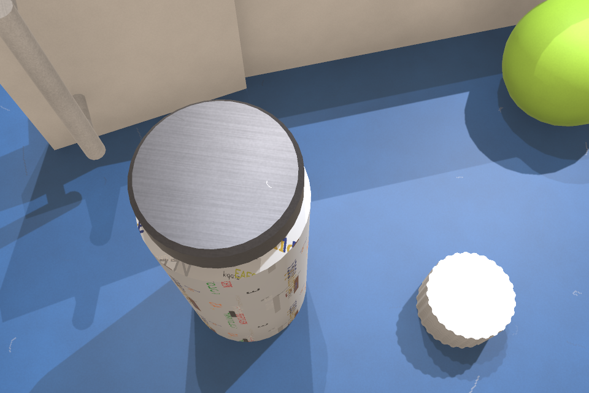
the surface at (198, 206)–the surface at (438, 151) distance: 8.2 inches
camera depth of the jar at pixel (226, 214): 6.7 inches
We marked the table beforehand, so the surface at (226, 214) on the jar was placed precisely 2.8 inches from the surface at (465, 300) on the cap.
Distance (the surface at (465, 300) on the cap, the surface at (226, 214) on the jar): 2.8 inches
